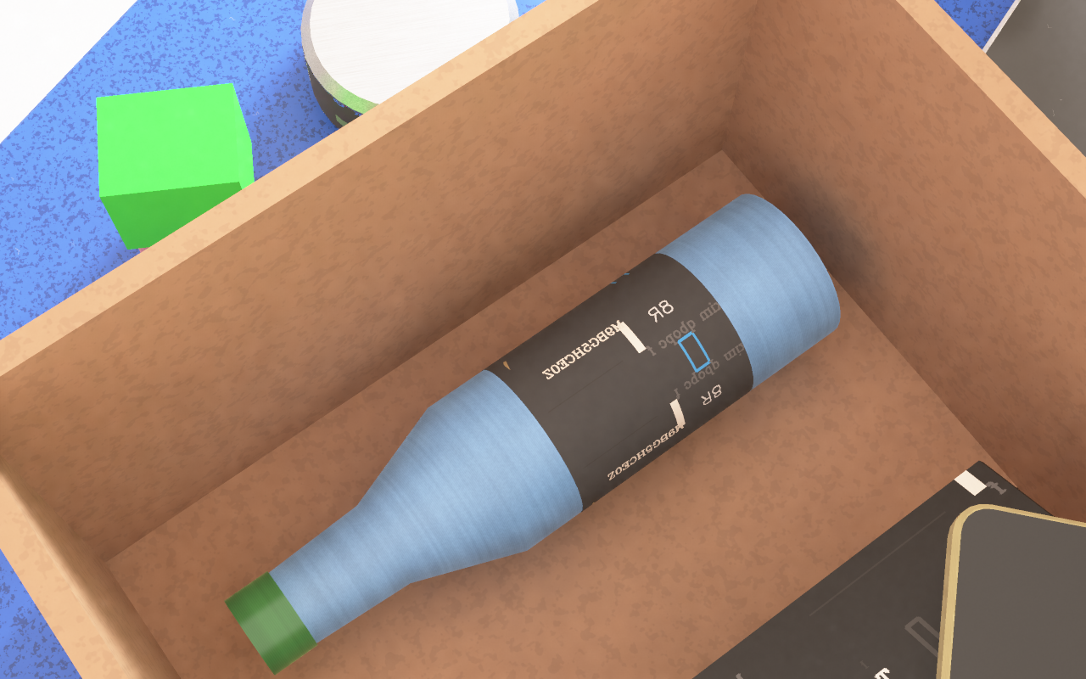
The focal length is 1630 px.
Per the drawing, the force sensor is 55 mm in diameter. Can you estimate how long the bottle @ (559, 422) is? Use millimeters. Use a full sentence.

The true length of the bottle @ (559, 422), not its pixel size, is 231 mm.

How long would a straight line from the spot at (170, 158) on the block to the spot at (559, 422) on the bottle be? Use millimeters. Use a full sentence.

As the crow flies, the spot at (170, 158) on the block to the spot at (559, 422) on the bottle is 160 mm.

